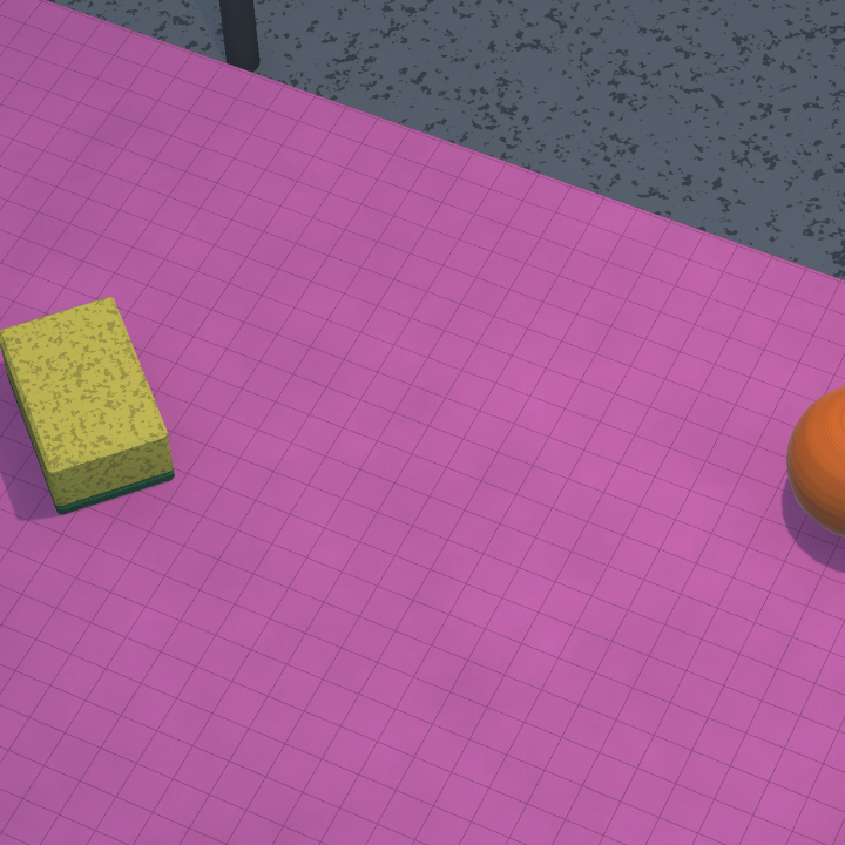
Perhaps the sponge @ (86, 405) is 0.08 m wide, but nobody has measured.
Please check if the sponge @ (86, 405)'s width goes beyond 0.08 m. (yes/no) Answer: no
